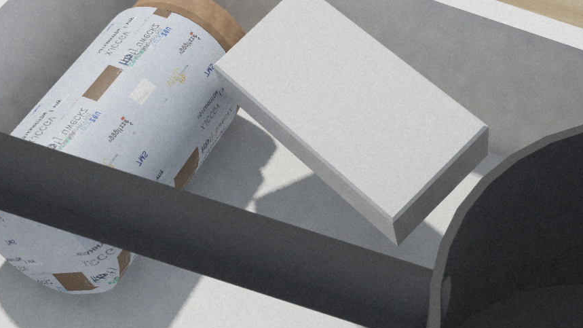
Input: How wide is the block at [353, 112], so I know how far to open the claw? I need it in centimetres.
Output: 5.2
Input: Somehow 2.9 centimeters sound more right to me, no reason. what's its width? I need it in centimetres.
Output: 5.2
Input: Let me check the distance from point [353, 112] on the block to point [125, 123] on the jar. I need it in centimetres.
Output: 8.3
